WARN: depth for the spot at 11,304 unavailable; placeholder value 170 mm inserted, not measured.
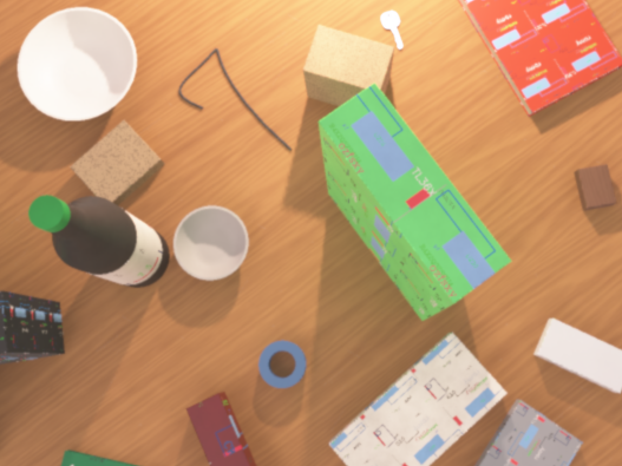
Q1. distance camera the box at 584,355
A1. 917 mm.

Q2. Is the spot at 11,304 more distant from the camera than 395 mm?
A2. Yes.

